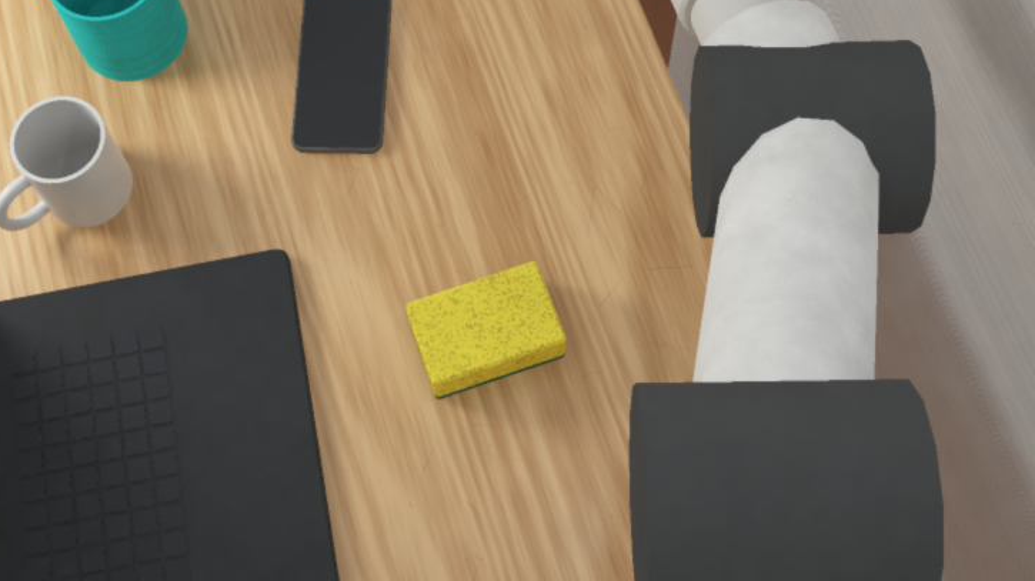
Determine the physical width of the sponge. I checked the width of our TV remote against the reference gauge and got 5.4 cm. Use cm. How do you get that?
Distance from the camera: about 105.7 cm
Edge pixels: (419, 352), (553, 307)
Apparent size = sqrt((553 - 419)^2 + (352 - 307)^2) = 141 px
Focal length: about 1510 px
Real size = distance from the camera * apparent size / focal length = 105.7 * 141 / 1510 = 9.9 cm
